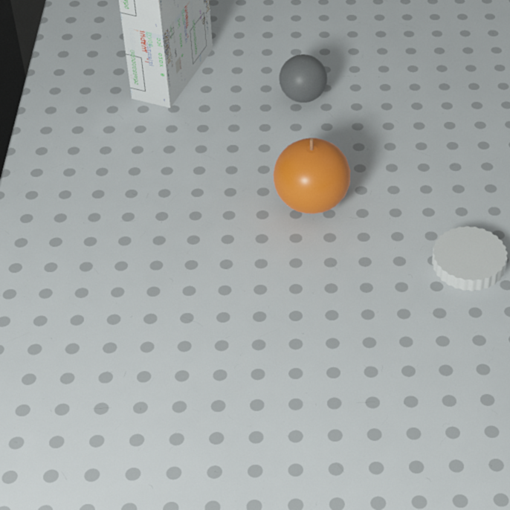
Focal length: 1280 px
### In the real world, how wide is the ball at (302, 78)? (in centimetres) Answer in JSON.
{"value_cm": 4}

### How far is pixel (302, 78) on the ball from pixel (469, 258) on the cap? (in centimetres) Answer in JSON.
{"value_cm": 23}

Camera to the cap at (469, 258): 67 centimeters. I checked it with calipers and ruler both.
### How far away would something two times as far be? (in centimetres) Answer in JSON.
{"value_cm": 134}

